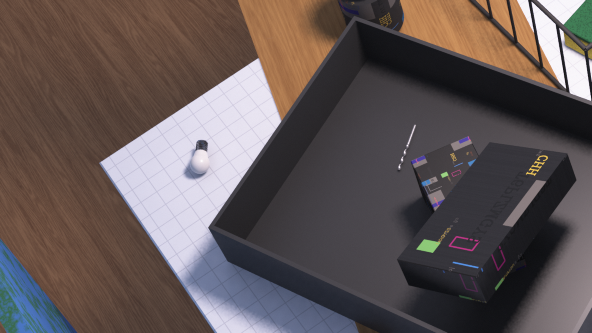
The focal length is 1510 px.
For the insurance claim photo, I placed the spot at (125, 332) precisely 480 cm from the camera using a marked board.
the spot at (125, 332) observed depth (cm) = 480
